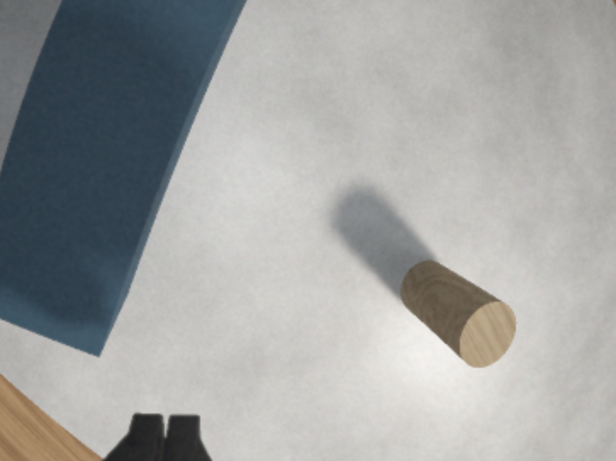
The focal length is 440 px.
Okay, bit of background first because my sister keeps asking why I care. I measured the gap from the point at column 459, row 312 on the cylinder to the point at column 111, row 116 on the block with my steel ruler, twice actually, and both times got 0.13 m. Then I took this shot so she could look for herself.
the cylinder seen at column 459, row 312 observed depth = 0.15 m
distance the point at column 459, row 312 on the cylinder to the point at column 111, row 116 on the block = 0.13 m
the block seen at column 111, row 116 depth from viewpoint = 0.1 m
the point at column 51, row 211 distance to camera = 0.1 m
